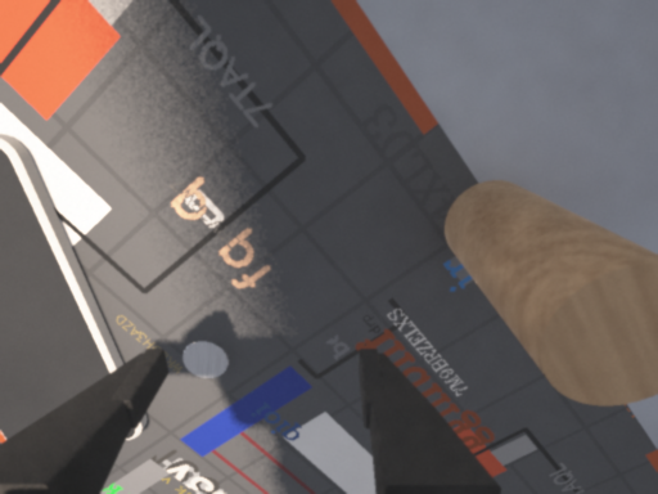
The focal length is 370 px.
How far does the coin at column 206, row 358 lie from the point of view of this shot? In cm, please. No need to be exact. ~17 cm
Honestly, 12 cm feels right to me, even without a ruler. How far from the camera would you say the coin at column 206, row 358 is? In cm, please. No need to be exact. ~17 cm
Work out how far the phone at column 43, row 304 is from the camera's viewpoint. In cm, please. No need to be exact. ~15 cm
